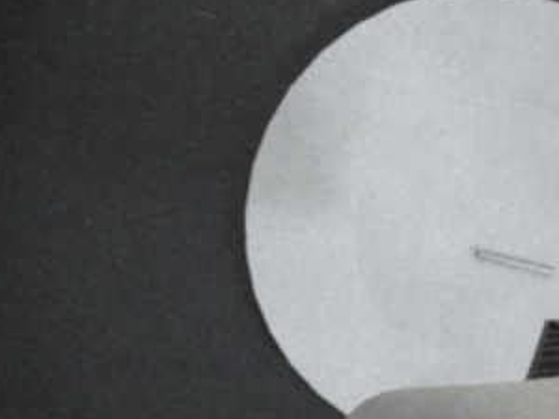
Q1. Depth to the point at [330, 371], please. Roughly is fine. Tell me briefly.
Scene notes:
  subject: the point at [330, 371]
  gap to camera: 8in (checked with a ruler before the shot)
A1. The depth is 8in.

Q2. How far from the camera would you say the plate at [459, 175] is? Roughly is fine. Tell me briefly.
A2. Depth: 7in.

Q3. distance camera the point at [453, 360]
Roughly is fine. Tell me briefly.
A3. It's 8in away.

